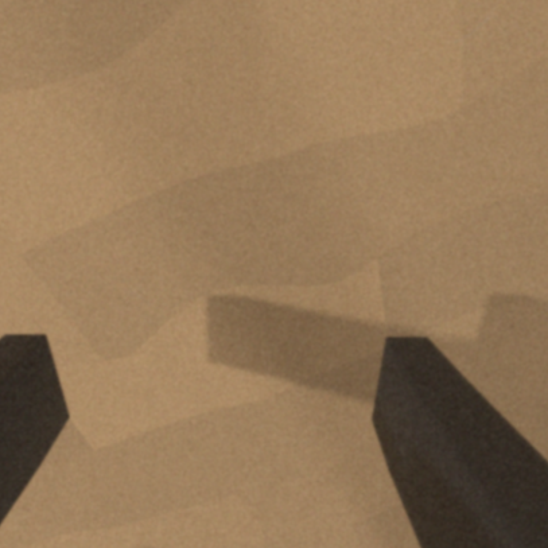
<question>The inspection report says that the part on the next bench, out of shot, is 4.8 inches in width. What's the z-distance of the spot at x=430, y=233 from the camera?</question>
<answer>4.8 inches</answer>
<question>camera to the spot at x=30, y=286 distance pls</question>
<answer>4.7 inches</answer>
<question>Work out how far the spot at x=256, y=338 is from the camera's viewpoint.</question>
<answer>5.2 inches</answer>
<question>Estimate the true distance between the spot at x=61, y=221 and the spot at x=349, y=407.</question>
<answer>4.4 inches</answer>
